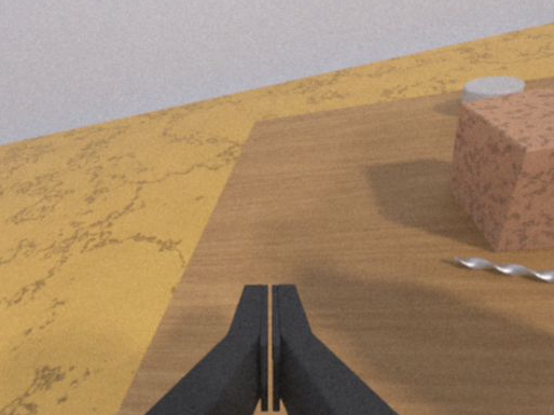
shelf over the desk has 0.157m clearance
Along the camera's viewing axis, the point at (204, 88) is 0.586m out.
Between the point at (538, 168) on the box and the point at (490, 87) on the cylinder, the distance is 0.187m.
